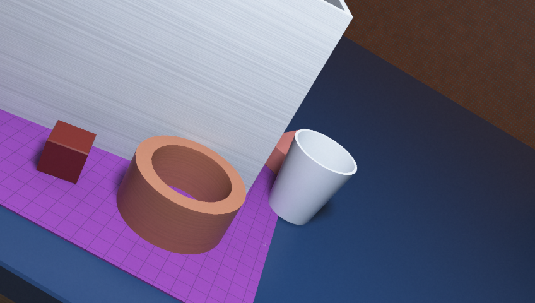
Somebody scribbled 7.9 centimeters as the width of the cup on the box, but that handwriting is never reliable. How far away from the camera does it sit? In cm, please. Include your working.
Physical span: about 6.3 cm
Endpoints: (285, 157), (329, 199)
Span in the image = sqrt((329 - 285)^2 + (199 - 157)^2) = 61 px
Focal length: about 540 px
Depth = focal length * physical span / span in the image = 540 * 6.3 / 61 = 55.8 cm
